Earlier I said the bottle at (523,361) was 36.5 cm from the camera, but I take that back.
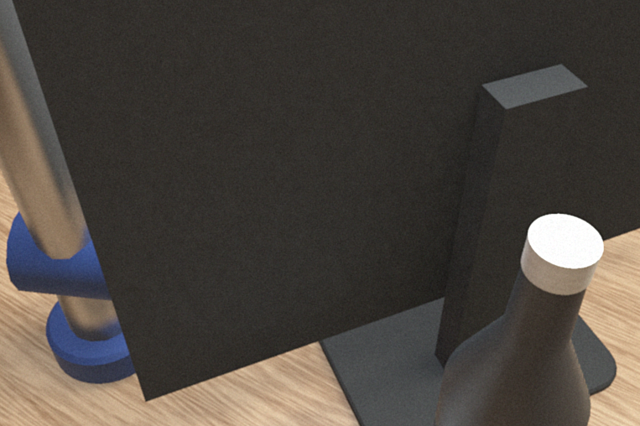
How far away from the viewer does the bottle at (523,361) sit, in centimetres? 33.3
